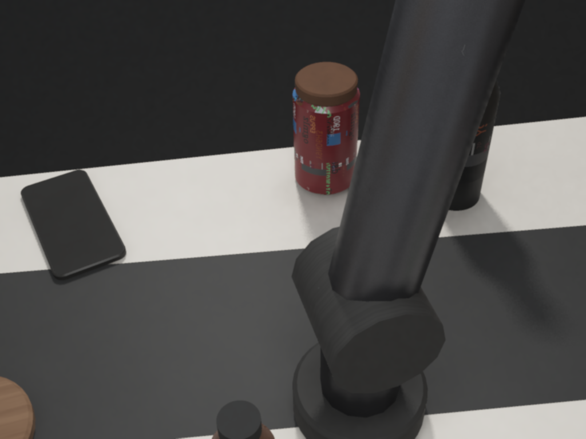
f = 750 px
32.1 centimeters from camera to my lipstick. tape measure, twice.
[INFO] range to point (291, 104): 243.6 centimeters.
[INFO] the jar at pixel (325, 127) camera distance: 78.3 centimeters.
